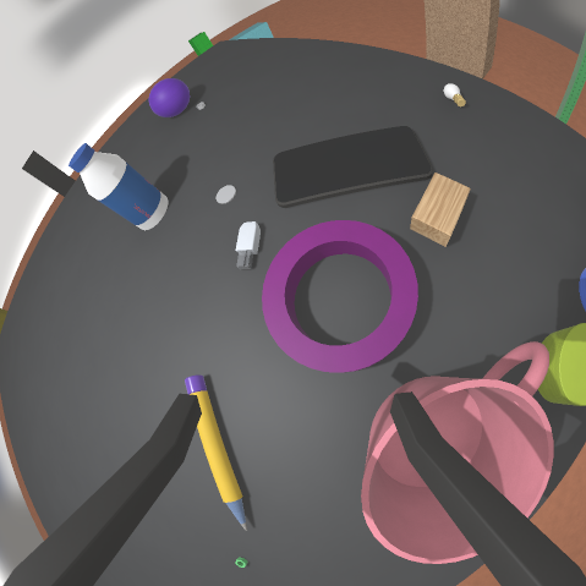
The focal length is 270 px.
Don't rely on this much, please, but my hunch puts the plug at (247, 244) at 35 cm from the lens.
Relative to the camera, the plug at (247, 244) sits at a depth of 24 cm.
